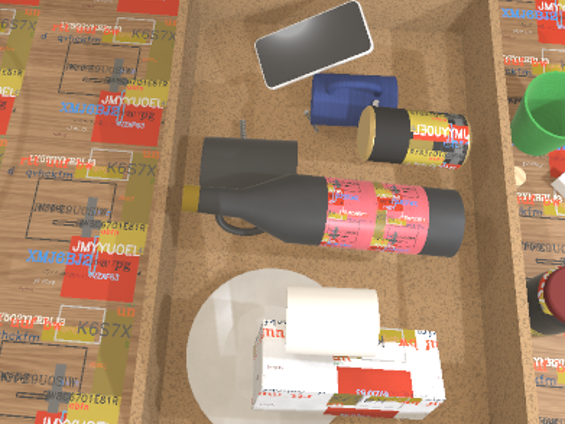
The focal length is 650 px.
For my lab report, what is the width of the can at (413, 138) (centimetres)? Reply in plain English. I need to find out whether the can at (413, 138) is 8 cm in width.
The can at (413, 138) measures 6 cm across.

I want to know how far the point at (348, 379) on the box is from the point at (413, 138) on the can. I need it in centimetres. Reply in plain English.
The Euclidean distance from the point at (348, 379) on the box to the point at (413, 138) on the can measures 27 cm.

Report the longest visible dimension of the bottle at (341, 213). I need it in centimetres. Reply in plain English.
The true length of the bottle at (341, 213), not its pixel size, is 30 cm.

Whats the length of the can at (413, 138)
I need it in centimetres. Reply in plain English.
The true length of the can at (413, 138), not its pixel size, is 13 cm.

